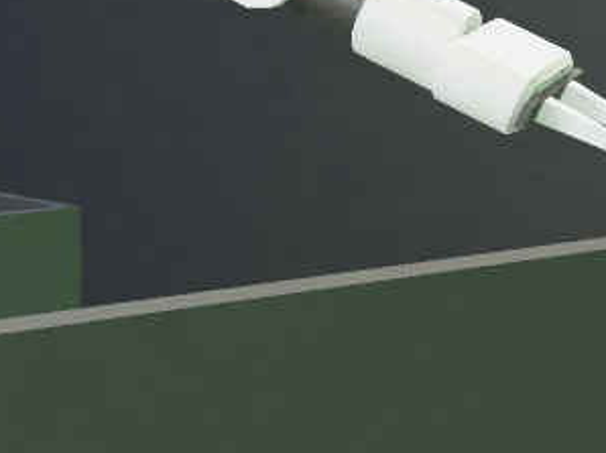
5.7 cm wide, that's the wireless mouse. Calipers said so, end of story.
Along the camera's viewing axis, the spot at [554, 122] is 131.7 cm out.
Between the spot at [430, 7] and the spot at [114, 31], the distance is 372.9 cm.
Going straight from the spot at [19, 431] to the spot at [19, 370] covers 1.9 cm.
